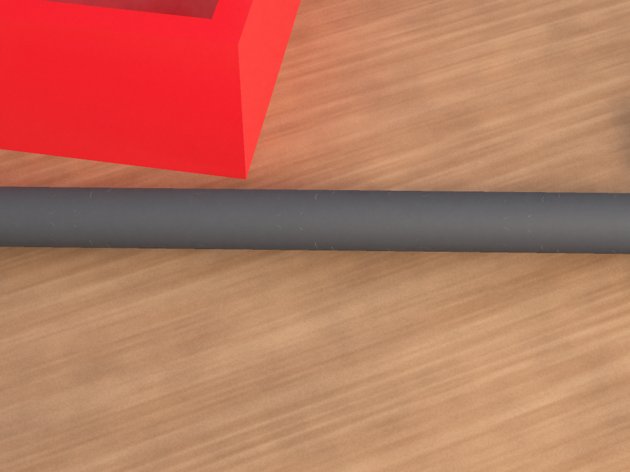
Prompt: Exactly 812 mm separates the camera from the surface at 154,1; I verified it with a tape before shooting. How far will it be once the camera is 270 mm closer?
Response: 542 mm.

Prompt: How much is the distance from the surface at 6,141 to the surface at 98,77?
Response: Approx. 72 mm.

